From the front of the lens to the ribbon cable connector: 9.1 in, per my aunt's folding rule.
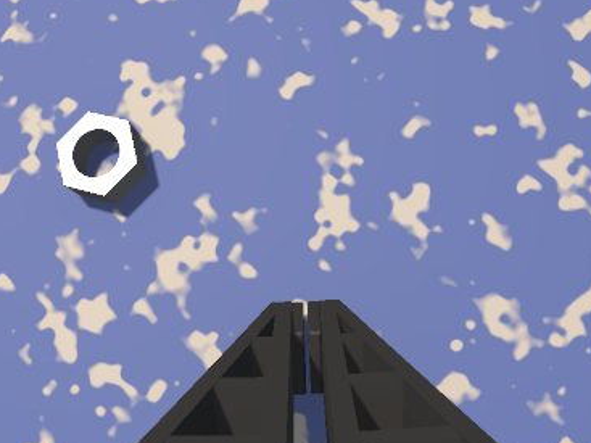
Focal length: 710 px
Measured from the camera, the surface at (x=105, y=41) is 6 in away.
